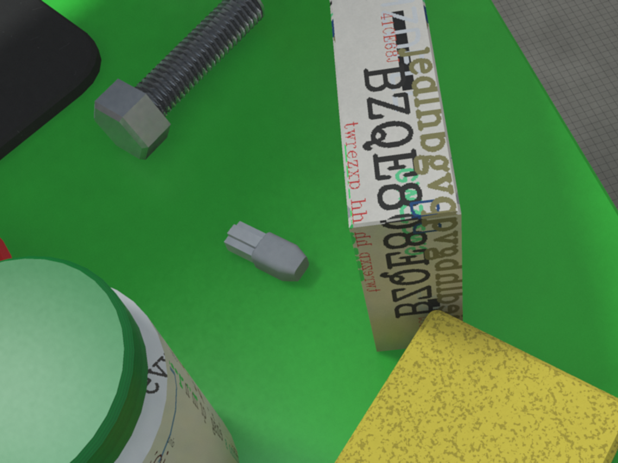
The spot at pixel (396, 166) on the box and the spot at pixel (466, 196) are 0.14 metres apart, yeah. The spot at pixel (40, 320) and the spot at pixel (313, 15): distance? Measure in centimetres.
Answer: 33.6
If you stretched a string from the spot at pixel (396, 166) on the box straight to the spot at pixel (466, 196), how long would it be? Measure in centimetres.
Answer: 14
